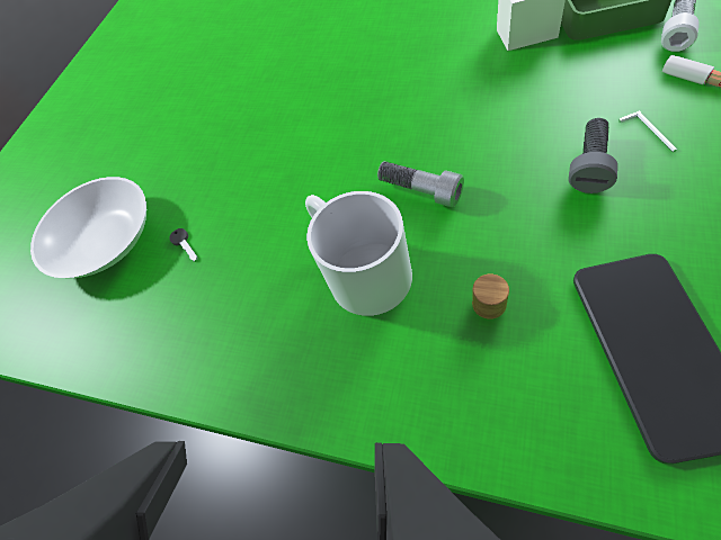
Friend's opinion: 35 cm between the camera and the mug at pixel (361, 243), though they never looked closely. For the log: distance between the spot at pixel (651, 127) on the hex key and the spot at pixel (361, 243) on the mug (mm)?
294 millimetres
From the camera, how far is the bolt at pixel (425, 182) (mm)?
437 millimetres
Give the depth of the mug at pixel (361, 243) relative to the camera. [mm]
436 millimetres
